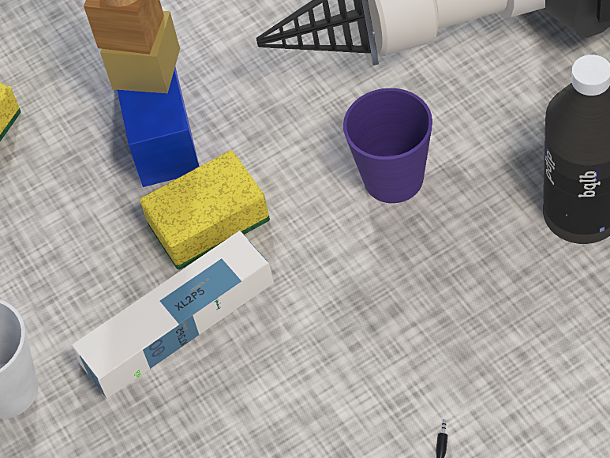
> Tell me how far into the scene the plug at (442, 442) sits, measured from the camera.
About 128 cm
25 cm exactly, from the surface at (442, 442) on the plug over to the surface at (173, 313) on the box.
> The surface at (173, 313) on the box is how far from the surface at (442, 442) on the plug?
25 cm
